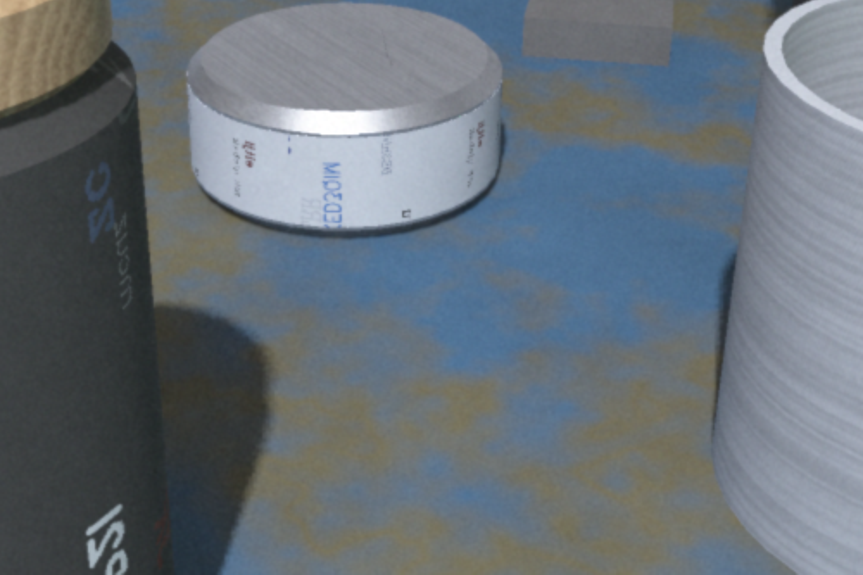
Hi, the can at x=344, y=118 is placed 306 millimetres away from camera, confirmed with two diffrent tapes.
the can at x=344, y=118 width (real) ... 69 millimetres.
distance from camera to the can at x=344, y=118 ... 306 millimetres.
